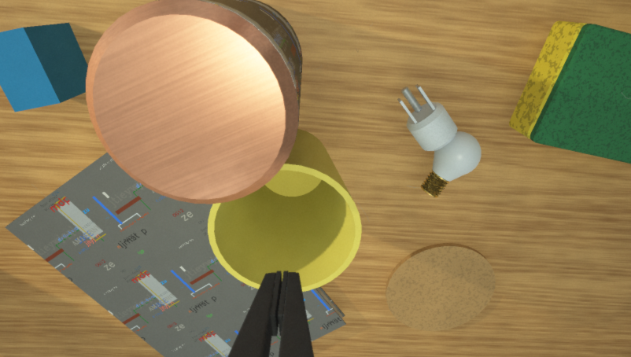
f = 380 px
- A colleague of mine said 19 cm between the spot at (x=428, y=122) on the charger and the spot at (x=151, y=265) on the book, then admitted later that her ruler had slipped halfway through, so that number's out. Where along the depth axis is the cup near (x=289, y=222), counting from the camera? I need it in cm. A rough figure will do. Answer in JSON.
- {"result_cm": 24}
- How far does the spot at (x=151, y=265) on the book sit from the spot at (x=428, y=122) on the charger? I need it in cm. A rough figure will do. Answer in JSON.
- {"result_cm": 22}
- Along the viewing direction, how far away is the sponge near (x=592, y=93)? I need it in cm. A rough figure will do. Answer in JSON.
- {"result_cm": 21}
